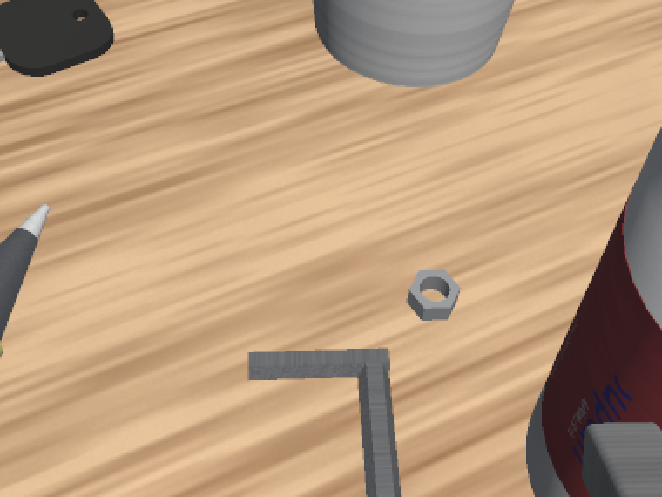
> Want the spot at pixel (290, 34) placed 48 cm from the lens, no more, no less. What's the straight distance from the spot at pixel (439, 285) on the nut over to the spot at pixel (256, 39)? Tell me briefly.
About 8.9 cm apart.
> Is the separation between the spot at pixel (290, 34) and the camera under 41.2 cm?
yes
